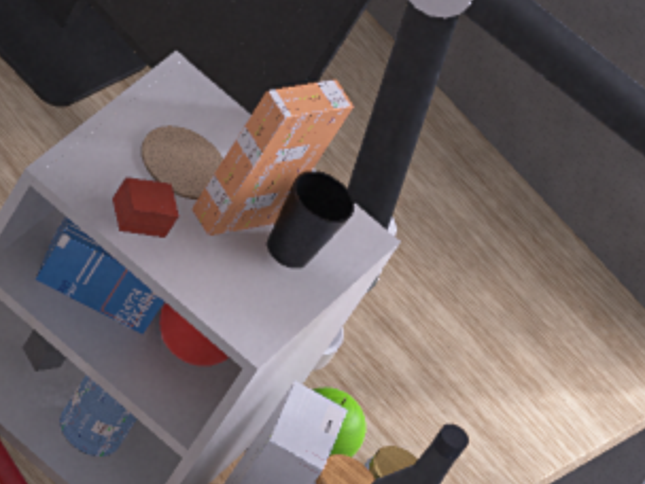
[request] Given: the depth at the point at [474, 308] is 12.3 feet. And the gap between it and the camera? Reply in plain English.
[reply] The range from the camera to the point at [474, 308] is 12.3 feet.
